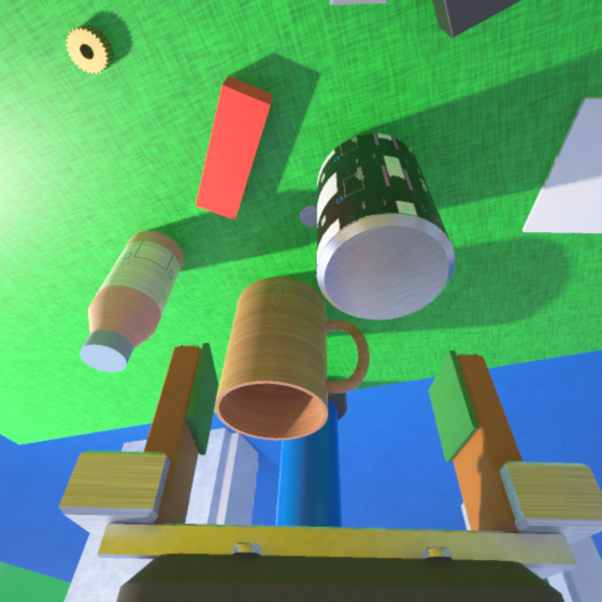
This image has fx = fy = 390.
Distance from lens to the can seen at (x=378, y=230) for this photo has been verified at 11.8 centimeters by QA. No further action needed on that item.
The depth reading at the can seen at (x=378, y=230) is 11.8 centimeters.
